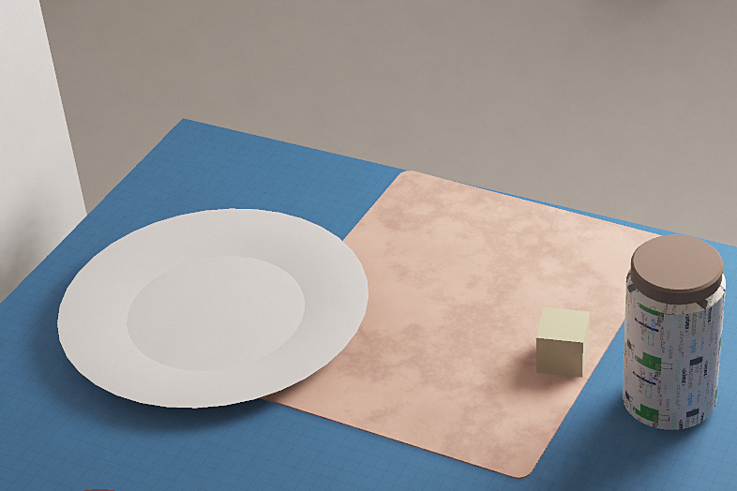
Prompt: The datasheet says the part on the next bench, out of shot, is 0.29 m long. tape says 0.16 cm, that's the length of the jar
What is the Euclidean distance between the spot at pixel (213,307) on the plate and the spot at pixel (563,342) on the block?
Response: 0.31 m.

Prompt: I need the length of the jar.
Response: I think there's been a mix-up: it looks like 0.16 m, not 0.16 cm.

